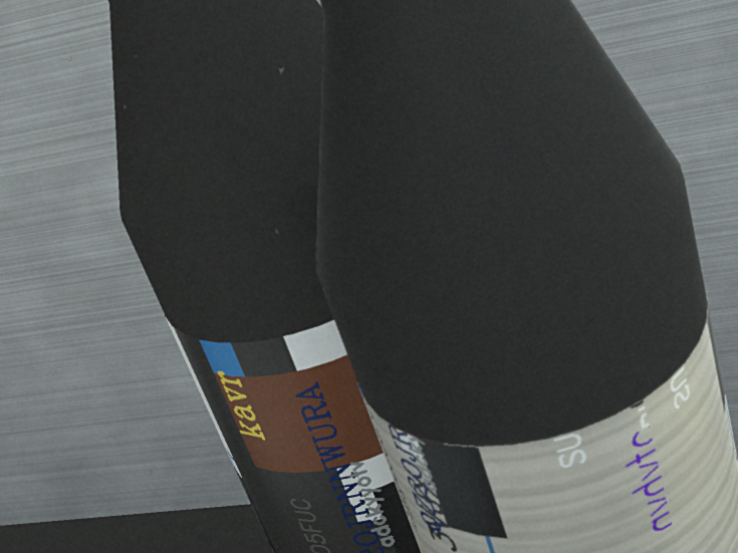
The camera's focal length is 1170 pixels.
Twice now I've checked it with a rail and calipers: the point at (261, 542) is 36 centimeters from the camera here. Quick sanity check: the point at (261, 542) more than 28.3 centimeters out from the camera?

yes

